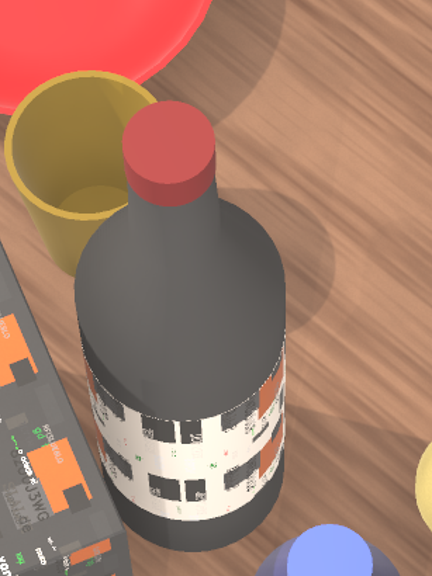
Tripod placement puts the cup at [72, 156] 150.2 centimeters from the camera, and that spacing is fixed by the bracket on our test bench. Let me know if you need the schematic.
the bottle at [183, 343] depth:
122.3 centimeters
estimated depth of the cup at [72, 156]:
150.2 centimeters
